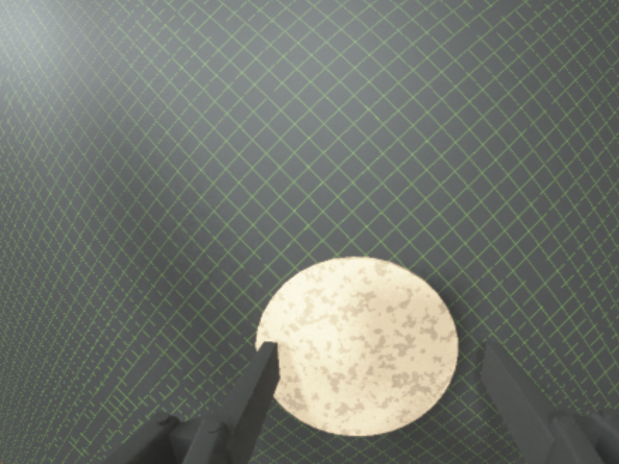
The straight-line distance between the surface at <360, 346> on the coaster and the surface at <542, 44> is 15.2 centimeters.
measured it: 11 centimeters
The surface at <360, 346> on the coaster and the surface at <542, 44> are 11 centimeters apart.
